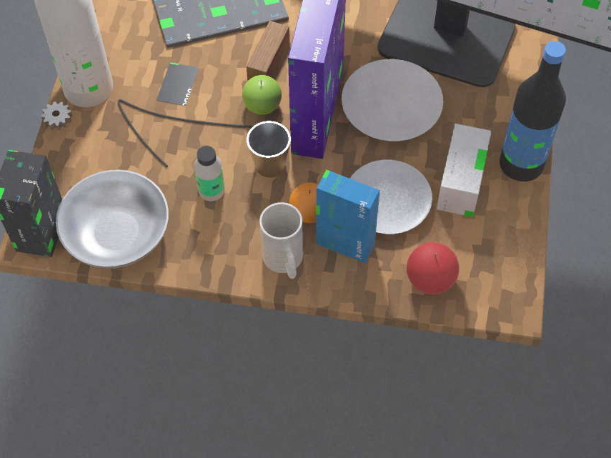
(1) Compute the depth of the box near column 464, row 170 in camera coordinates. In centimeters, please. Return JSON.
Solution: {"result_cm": 179}
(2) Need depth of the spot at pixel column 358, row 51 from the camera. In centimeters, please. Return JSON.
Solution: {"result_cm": 201}
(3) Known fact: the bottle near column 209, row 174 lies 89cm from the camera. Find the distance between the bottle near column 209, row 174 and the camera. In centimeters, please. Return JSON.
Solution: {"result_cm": 89}
